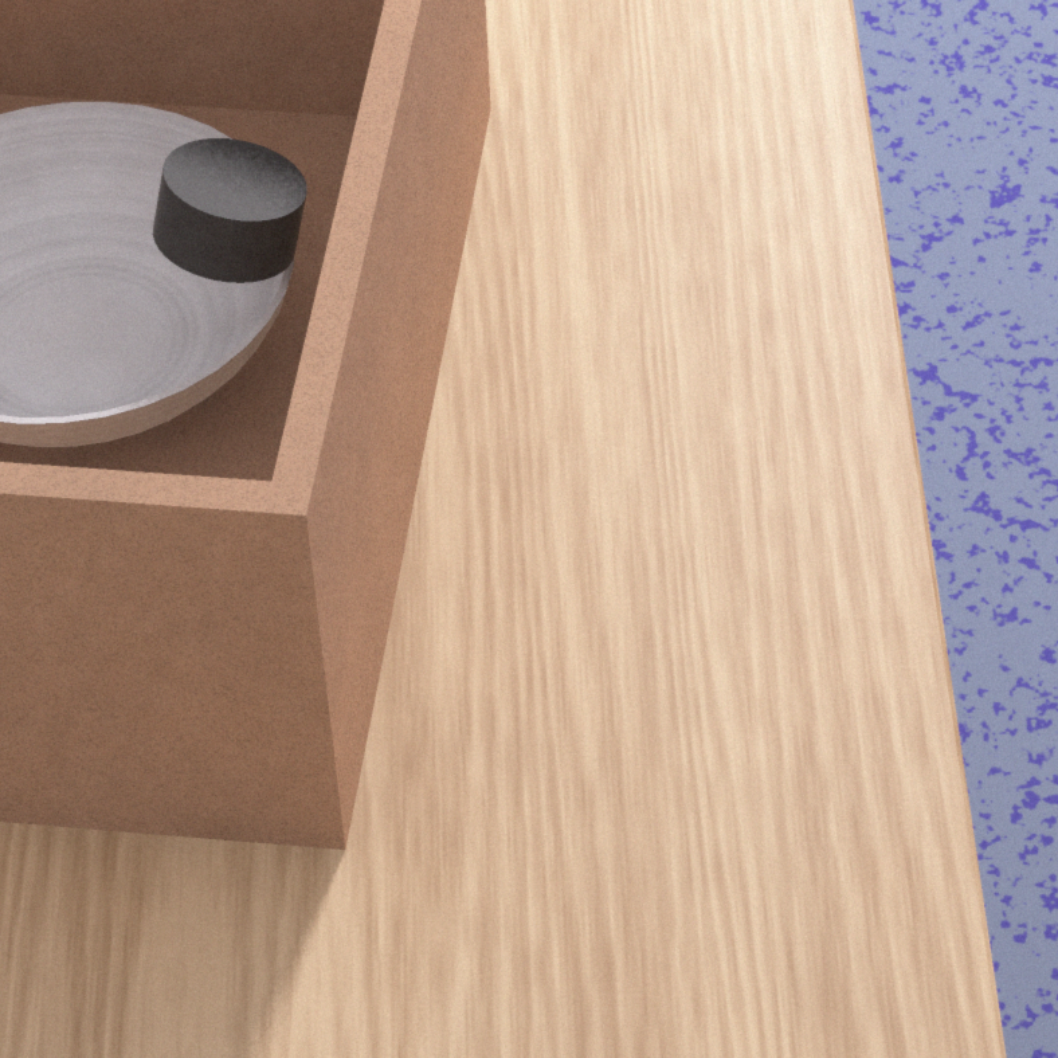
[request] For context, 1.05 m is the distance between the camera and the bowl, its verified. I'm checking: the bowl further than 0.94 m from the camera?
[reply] Yes.
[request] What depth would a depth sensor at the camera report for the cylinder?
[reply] Around 0.97 m.
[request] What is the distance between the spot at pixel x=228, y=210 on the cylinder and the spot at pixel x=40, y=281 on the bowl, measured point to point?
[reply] Around 0.1 m.
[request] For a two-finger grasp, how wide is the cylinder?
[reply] Around 0.04 m.
